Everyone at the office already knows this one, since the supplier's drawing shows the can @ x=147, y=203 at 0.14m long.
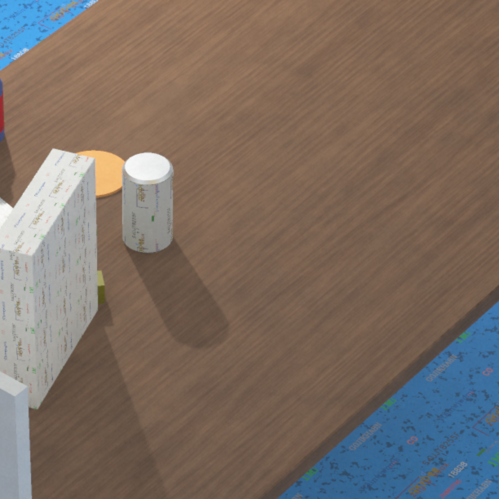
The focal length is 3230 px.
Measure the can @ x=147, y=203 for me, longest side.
0.14m

